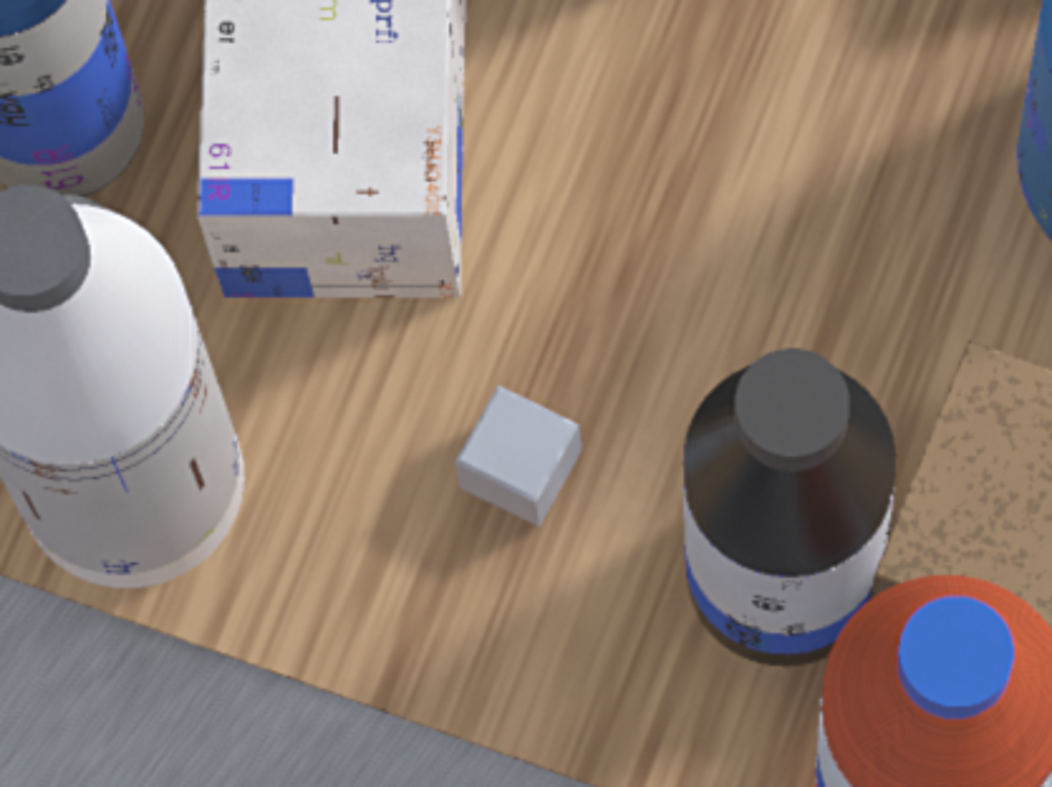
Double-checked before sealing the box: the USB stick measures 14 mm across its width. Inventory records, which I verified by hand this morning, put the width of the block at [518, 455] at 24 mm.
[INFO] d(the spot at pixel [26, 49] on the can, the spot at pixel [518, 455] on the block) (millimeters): 146
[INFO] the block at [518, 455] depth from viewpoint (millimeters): 992
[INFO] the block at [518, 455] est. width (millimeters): 24
